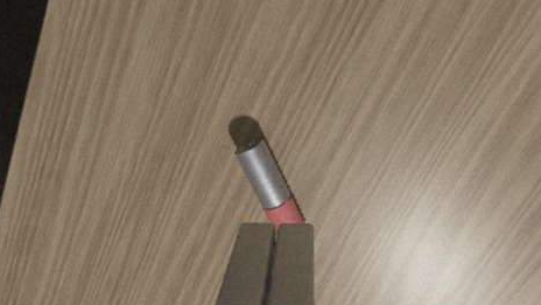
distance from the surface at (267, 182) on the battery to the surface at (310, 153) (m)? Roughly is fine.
0.03

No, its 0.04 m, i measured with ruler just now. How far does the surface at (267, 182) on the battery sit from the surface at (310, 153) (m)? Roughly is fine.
0.04

